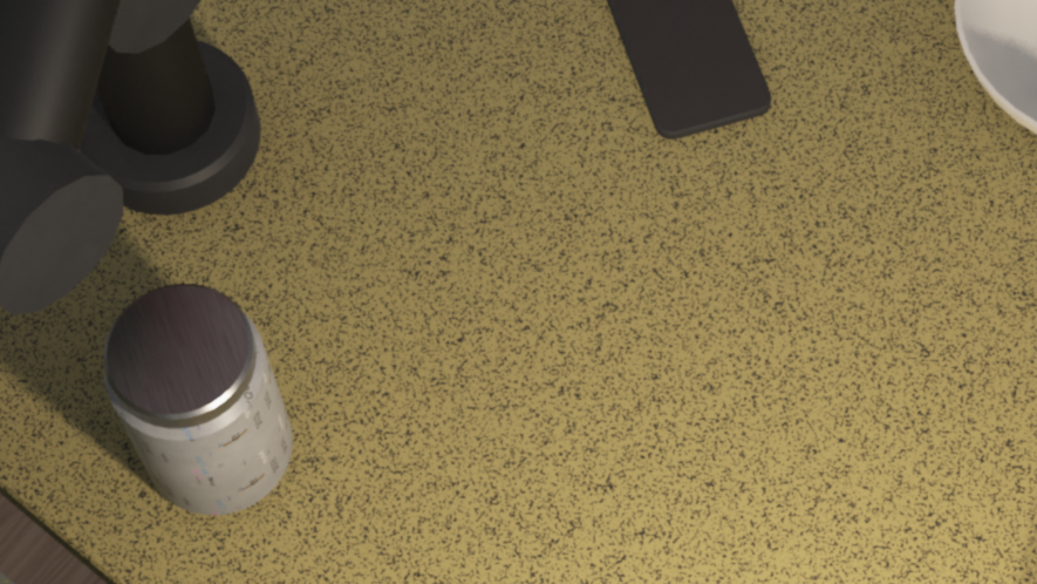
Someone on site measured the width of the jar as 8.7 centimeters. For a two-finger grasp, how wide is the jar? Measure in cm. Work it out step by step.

Physical size ≈ 8.7 cm (your figure)
There's nothing to calculate: the width is 8.7 cm.
